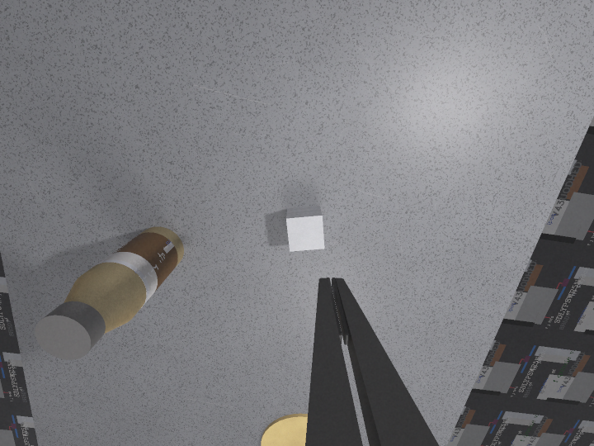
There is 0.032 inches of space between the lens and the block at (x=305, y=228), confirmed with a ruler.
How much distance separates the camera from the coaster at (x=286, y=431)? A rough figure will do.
14 inches

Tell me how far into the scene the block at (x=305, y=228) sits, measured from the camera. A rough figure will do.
Roughly 9 inches. The 0.032 inches figure must have the wrong number or unit.

